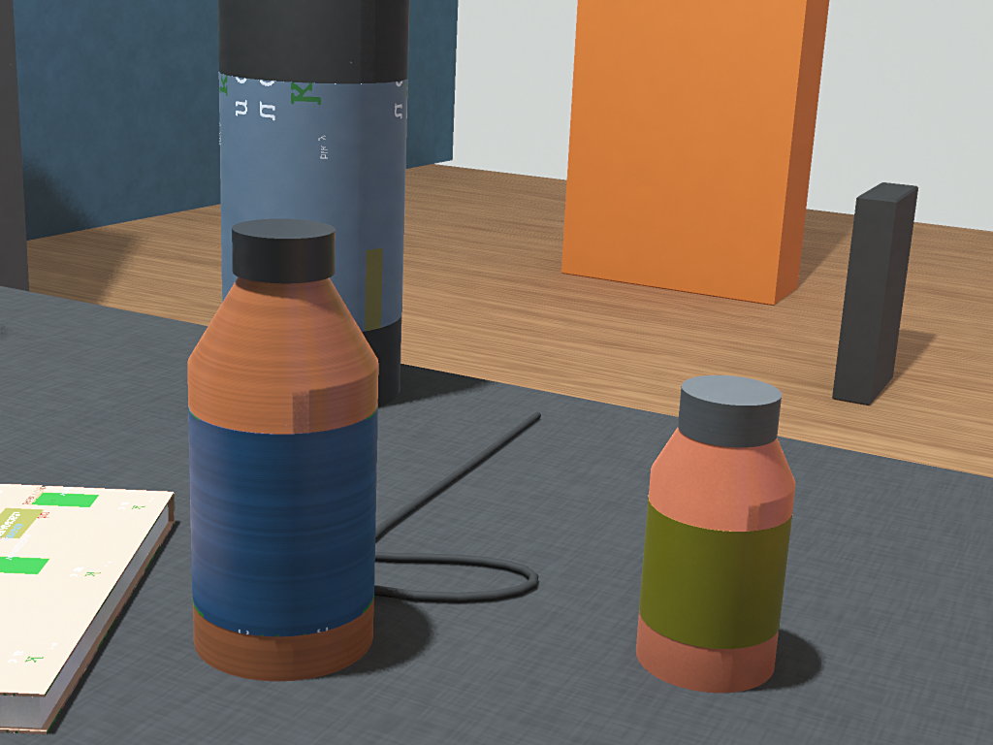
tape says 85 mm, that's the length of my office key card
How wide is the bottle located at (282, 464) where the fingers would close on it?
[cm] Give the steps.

Depth ≈ 40.7 cm
Opposite edges: (189, 449), (376, 449)
Size in pixels = 376 - 189 = 187 px
Focal length ≈ 1360 px
True size = depth * size in pixels / focal length = 40.7 * 187 / 1360 = 5.6 cm
